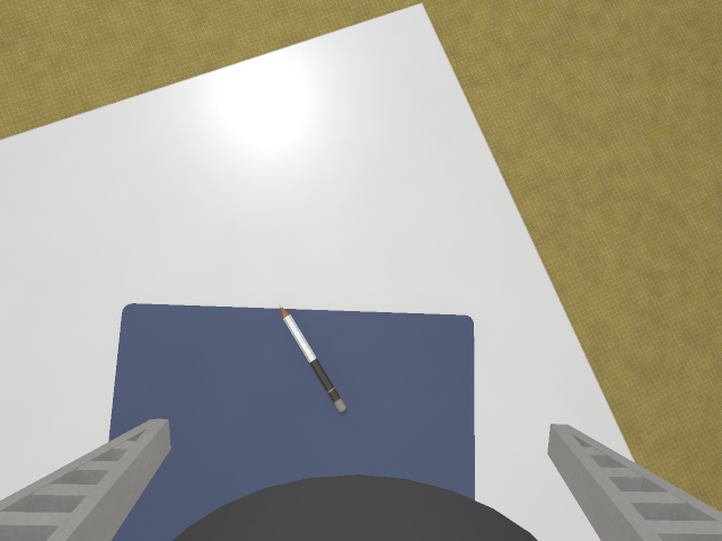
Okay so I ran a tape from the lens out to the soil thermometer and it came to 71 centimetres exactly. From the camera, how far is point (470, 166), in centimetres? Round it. 44 centimetres
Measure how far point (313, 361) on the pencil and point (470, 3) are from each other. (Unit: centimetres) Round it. 142 centimetres
